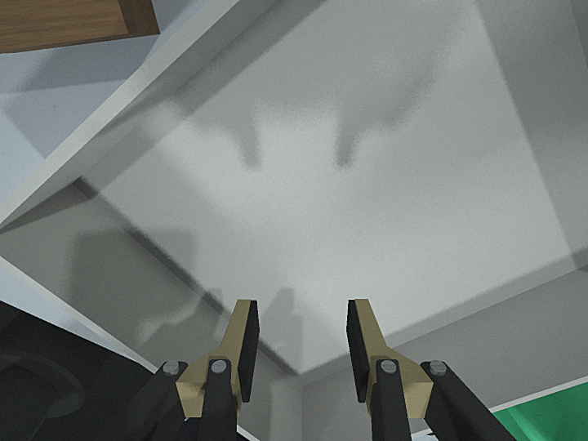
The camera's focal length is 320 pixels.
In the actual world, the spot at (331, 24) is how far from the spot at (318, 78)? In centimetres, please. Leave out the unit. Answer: 2.4
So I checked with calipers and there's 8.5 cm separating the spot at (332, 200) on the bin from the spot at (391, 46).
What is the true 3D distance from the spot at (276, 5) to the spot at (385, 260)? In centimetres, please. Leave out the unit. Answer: 15.8
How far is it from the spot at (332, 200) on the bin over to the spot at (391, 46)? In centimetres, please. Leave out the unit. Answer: 8.5
